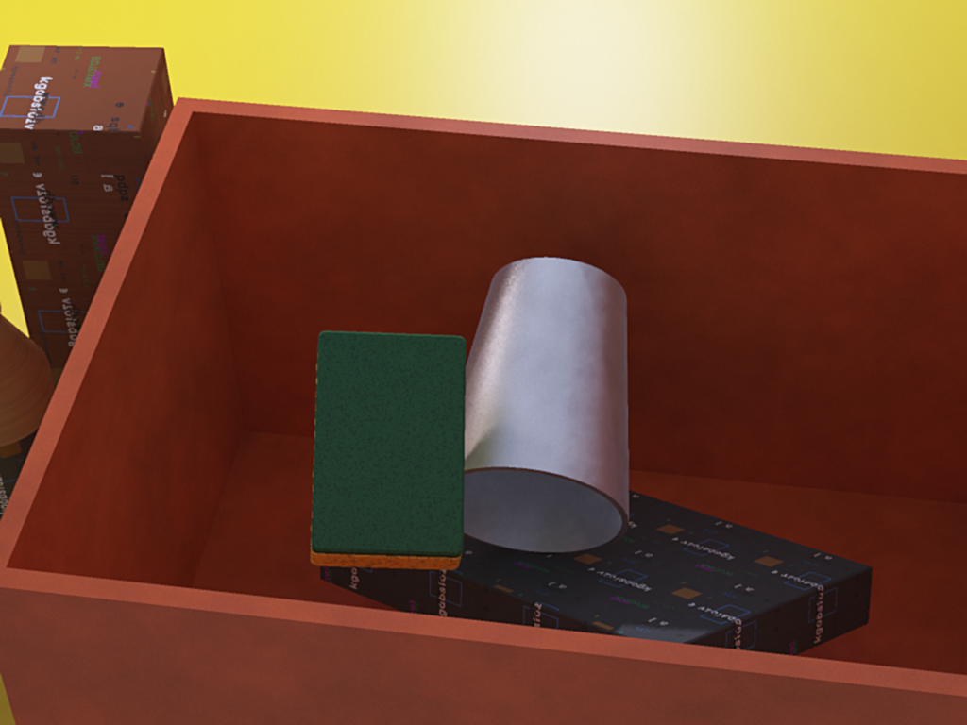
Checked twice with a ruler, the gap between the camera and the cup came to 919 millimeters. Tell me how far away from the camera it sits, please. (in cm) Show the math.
Depth = 91.9 cm (given)
No estimate is needed, so the answer is 91.9 cm.
